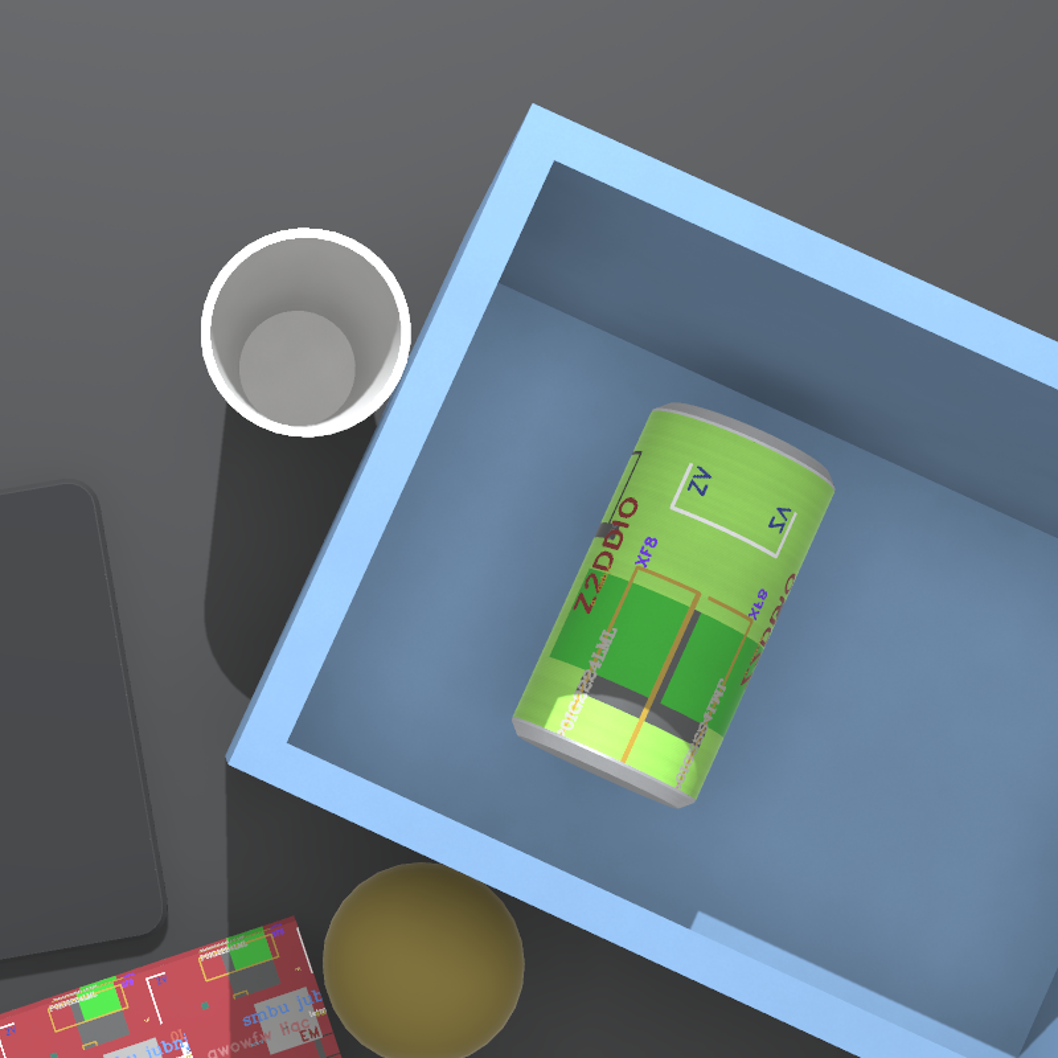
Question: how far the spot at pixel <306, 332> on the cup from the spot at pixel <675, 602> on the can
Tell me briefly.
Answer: Close to 16.4 centimetres.

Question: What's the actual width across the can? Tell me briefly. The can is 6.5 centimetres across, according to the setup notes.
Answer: You said it's 6.5 centimetres.

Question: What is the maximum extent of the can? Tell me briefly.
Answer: 12.3 centimetres end to end.

